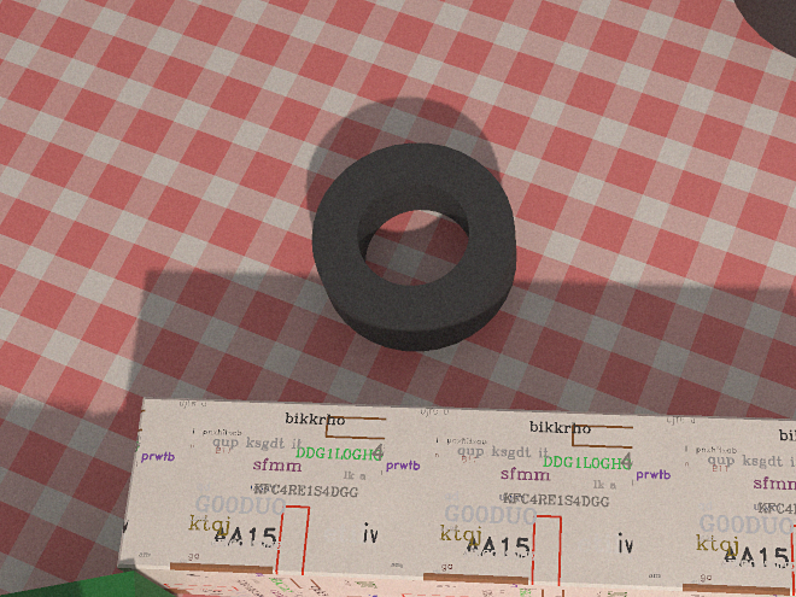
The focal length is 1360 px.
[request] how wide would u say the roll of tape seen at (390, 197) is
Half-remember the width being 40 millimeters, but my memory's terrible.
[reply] 57 millimeters
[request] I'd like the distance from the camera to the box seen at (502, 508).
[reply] 334 millimeters
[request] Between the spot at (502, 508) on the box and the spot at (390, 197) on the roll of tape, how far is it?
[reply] 106 millimeters
